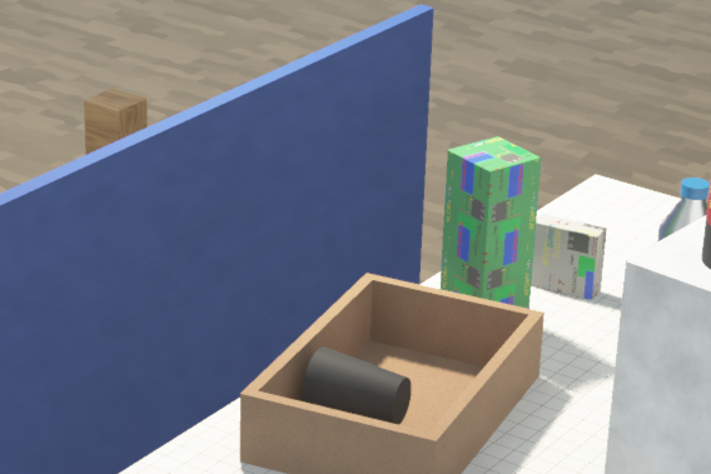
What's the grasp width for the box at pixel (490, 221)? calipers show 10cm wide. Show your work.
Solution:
Actual span = 10.0 cm (from the question)
Answer: 10.0 cm
